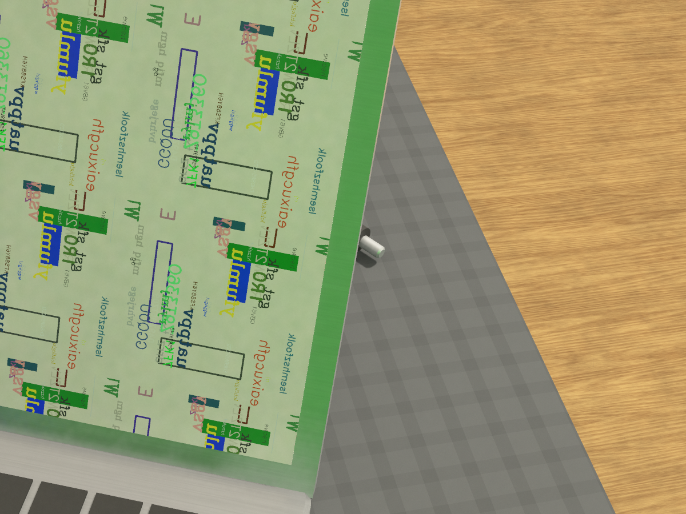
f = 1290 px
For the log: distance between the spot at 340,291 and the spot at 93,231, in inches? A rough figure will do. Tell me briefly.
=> The distance from the spot at 340,291 to the spot at 93,231 is 3 inches.
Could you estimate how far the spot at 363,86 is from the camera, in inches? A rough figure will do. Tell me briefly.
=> The distance between the lens and the spot at 363,86 is 16 inches.
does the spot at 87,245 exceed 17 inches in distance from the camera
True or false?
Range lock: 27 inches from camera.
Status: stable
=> true
